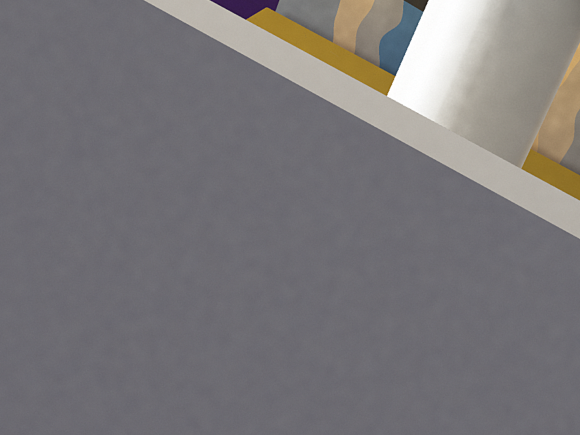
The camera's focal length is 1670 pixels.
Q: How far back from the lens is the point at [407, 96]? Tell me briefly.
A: Somewhere near 650 mm.
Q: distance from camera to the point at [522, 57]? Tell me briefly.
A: 633 mm.
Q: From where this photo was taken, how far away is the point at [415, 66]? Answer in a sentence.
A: It's 650 mm away.
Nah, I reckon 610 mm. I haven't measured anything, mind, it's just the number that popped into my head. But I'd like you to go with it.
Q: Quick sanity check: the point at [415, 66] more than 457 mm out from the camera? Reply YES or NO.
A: YES
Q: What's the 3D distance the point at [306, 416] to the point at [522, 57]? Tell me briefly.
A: Around 190 mm.
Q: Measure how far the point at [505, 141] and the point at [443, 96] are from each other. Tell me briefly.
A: Roughly 30 mm.
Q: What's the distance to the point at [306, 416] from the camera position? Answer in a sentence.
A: I'd say 513 mm.
